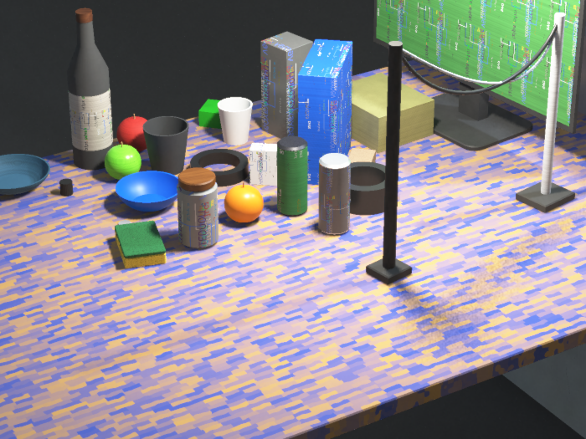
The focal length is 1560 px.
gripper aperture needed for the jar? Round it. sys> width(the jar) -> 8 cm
8 cm

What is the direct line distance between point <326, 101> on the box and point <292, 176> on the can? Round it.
Straight line: 19 cm.

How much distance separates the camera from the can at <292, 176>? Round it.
That's 326 cm.

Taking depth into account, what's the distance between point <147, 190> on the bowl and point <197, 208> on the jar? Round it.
Straight line: 29 cm.

